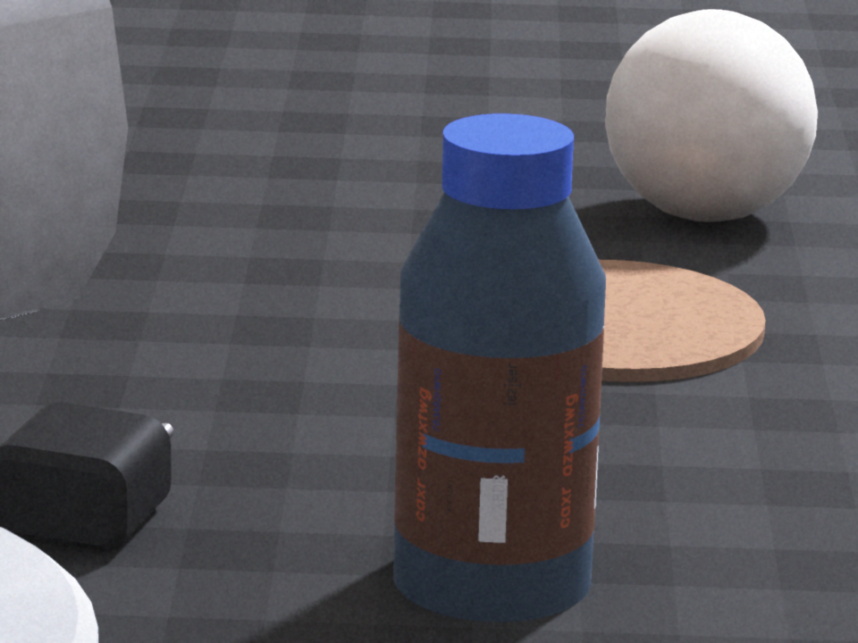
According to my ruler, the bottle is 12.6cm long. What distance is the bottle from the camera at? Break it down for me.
True size = 12.6 cm, as given
Opposite edges: (490, 620), (509, 114)
Size in the image = √((509 - 490)² + (620 - 114)²) = 506 px
Focal length ≈ 3200 px
Depth = focal length · true size / size in the image = 3200 · 12.6 / 506 = 79.7 cm
